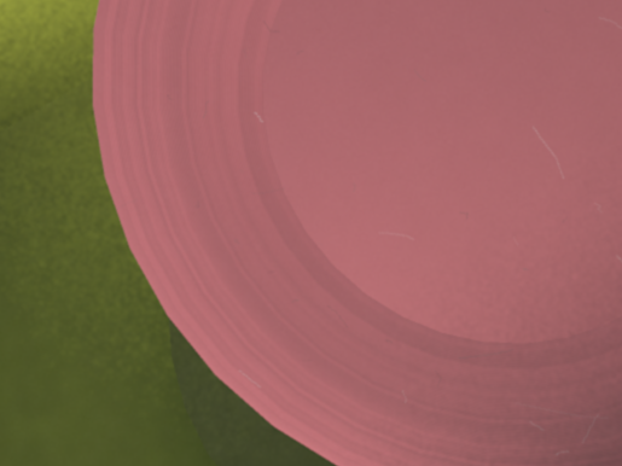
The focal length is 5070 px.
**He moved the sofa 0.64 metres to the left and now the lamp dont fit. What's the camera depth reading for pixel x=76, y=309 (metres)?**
1.56 metres

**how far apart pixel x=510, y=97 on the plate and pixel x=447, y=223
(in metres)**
0.04 metres

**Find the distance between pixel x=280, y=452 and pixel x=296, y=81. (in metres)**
0.15 metres

